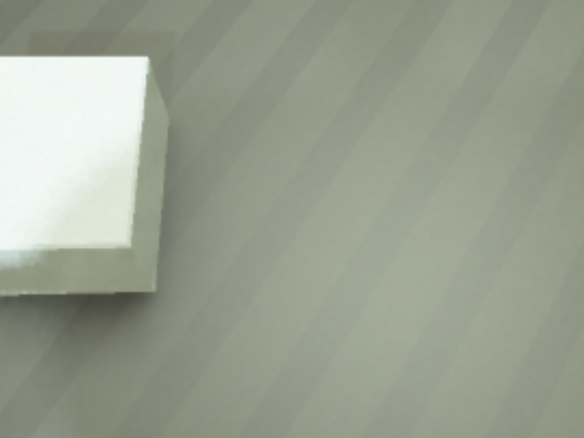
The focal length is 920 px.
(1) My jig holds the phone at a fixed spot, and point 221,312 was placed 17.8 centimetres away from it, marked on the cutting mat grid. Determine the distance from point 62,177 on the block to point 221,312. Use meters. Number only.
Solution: 0.039
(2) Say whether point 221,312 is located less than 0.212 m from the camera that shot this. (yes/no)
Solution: Yes
